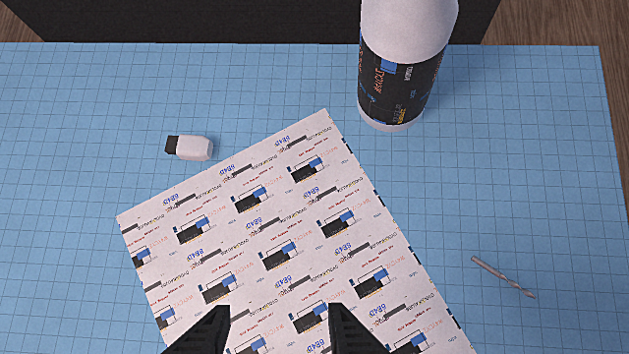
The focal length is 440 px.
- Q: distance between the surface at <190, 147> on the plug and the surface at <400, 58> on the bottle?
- 7.8in
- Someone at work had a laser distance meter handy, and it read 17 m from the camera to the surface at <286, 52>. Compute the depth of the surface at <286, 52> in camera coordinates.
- Roughly 16.9in. The 17 m figure must have the wrong number or unit.
